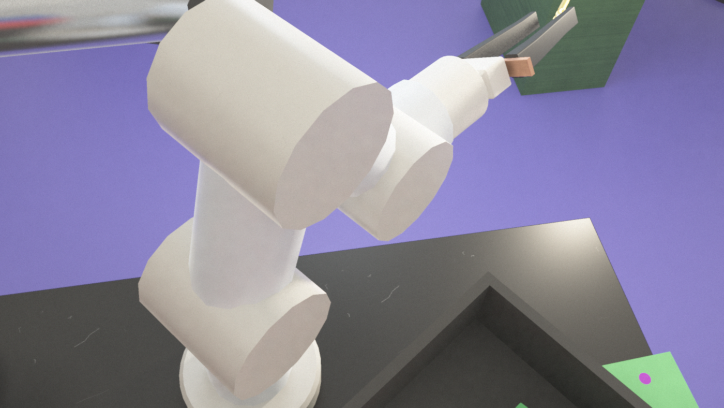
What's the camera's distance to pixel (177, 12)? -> about 50.9 centimeters
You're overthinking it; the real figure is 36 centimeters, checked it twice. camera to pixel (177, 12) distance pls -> 36 centimeters
